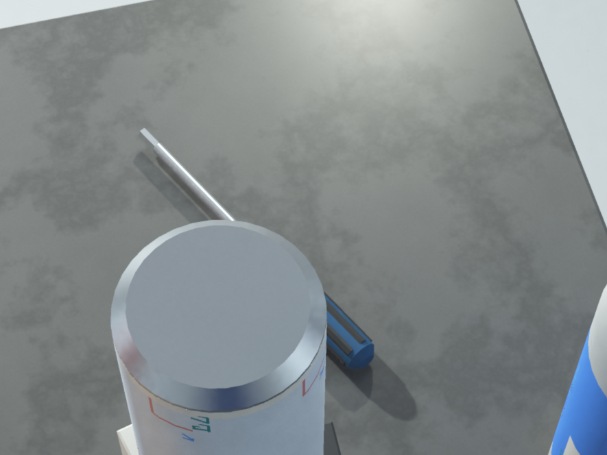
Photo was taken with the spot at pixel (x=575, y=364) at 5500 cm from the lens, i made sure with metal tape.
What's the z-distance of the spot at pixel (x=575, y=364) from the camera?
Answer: 5500 cm can't be right. It looks like about 61.1 cm.
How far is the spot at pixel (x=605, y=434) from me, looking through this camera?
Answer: 50.9 cm
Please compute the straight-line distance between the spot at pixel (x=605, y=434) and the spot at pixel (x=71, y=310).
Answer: 21.9 cm
